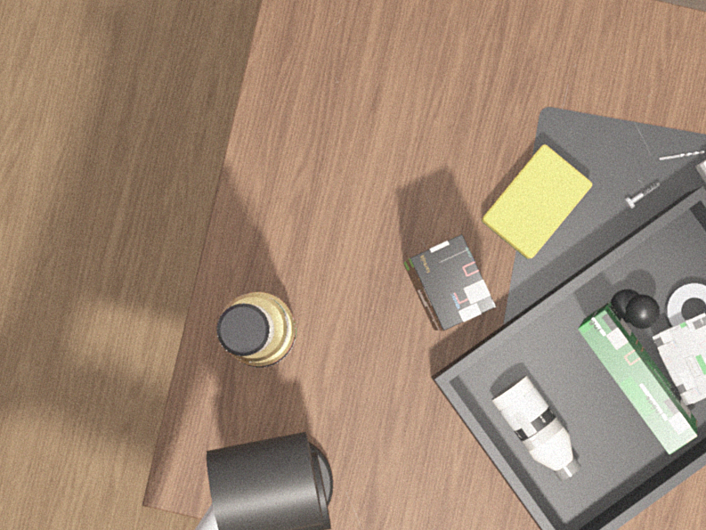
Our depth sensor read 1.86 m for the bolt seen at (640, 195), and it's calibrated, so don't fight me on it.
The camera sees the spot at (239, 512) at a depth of 1.37 m.
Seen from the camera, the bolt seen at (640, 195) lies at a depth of 1.86 m.
